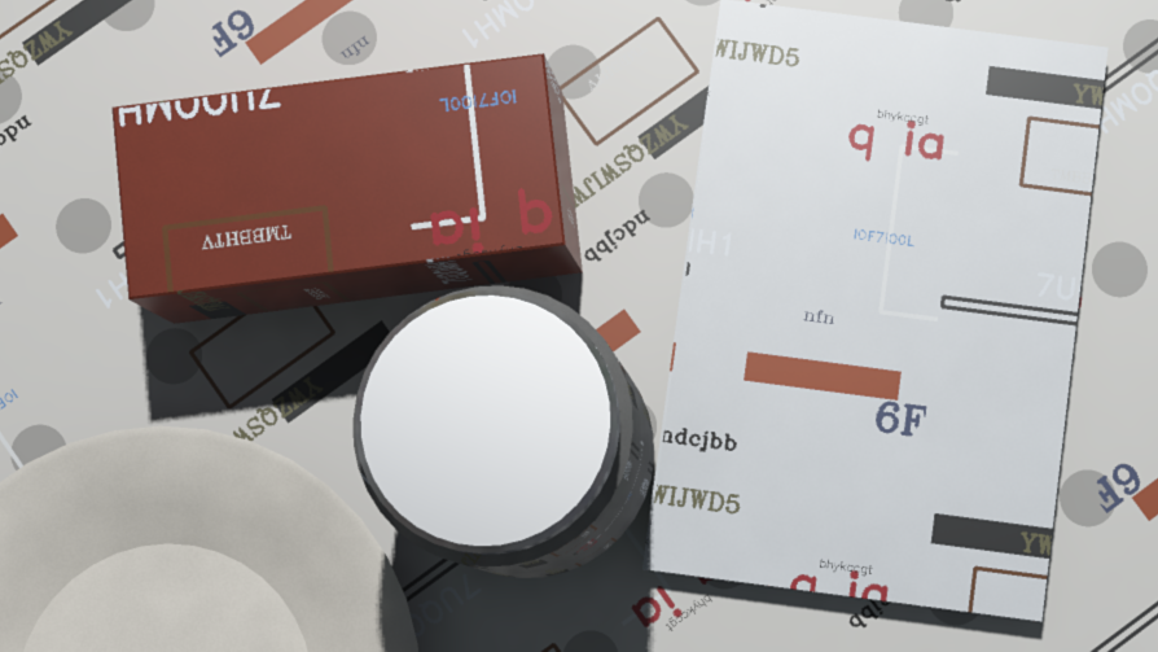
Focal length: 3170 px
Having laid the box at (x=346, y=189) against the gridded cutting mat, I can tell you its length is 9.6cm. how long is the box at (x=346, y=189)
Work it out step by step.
Real size = 9.6 cm (given)
So the length is 9.6 cm.
